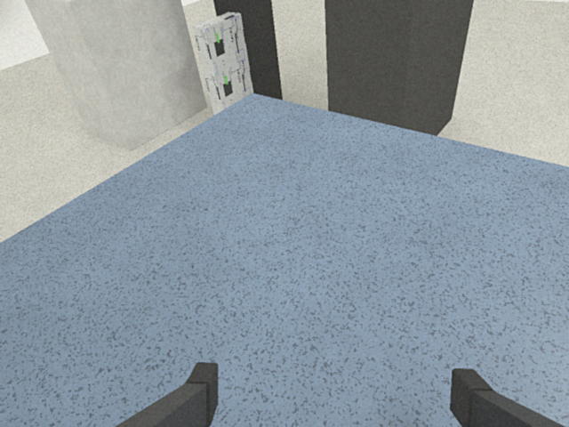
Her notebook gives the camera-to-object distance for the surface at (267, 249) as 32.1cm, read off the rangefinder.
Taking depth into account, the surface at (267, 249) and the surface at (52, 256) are 19.1cm apart.
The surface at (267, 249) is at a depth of 32.1cm.
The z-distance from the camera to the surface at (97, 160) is 234.7cm.
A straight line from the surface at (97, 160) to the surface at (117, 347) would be 235.1cm long.
